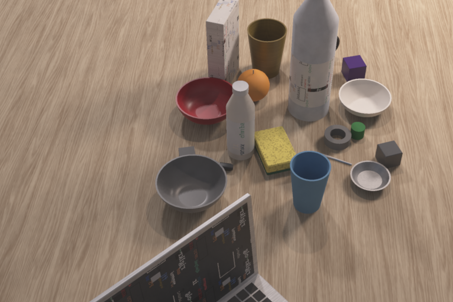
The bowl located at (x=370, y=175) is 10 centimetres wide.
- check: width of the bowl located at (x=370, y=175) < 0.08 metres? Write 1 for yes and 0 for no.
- 0
